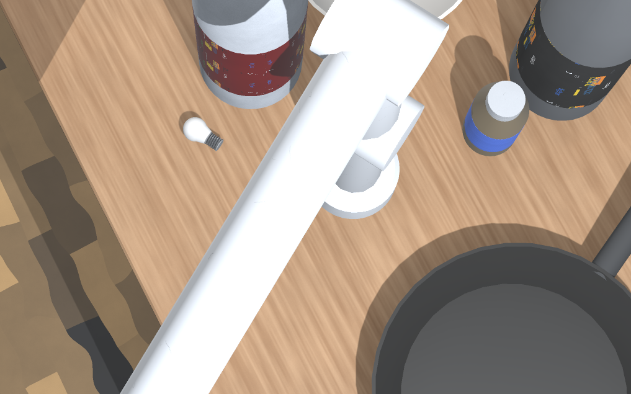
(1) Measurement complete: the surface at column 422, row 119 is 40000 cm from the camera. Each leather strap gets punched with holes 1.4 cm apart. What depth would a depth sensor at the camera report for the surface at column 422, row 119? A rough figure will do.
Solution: Roughly 138 cm. The 40000 cm figure must have the wrong number or unit.
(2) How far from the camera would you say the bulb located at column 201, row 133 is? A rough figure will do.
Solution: Somewhere near 135 cm.
